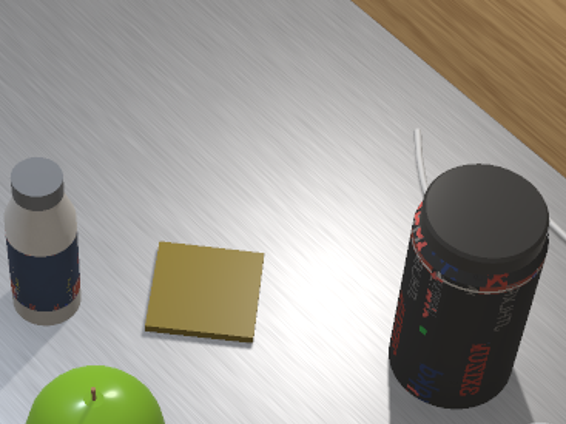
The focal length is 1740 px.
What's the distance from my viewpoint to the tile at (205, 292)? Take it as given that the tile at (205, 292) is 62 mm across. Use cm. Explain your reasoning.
True span ≈ 6.2 cm (as stated)
Edges: (151, 286), (258, 298)
Span in the image = √((258 − 151)² + (298 − 286)²) = 108 px
Distance from the camera = focal length × true span / span in the image = 1740 × 6.2 / 108 = 99.9 cm
